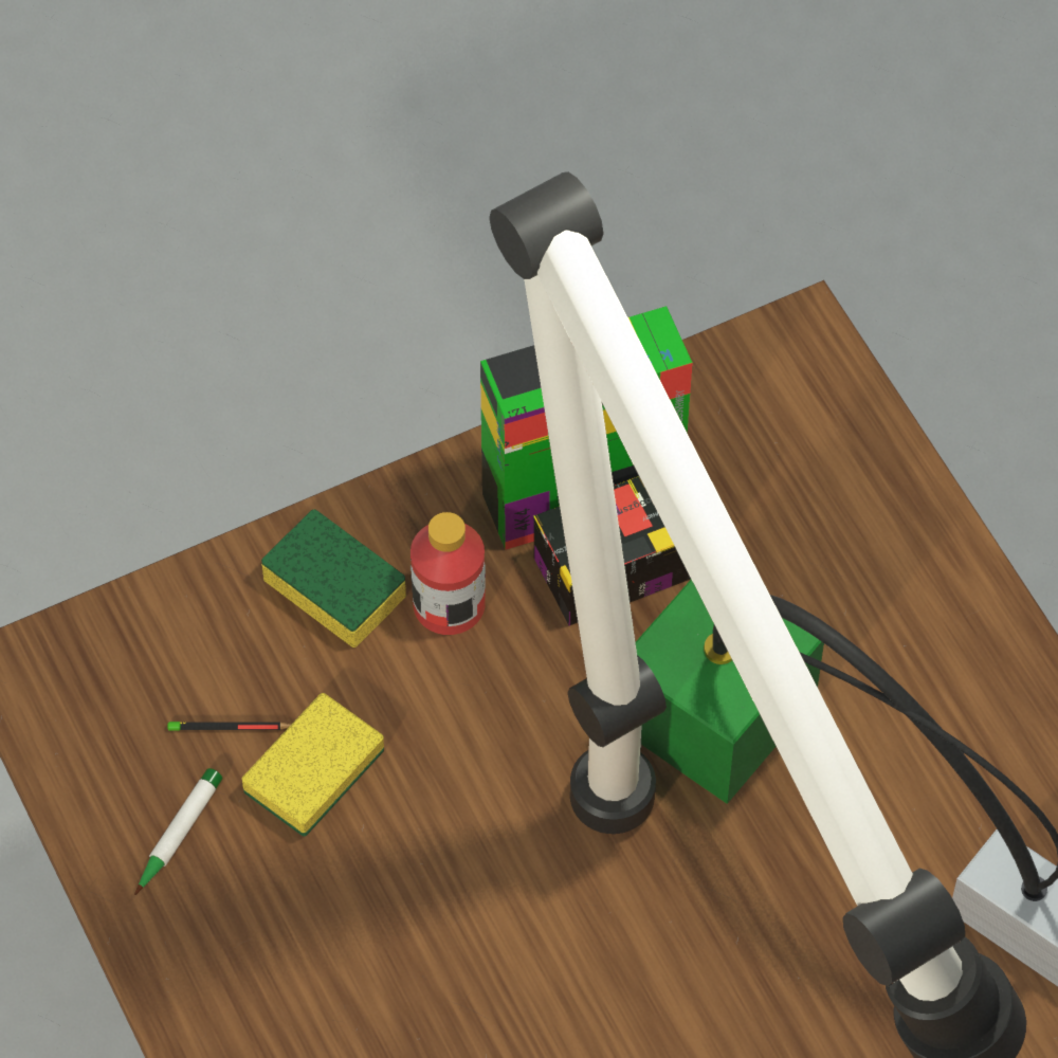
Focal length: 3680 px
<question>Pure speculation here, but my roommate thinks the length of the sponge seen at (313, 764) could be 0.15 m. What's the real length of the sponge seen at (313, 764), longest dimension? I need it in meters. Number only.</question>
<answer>0.11</answer>
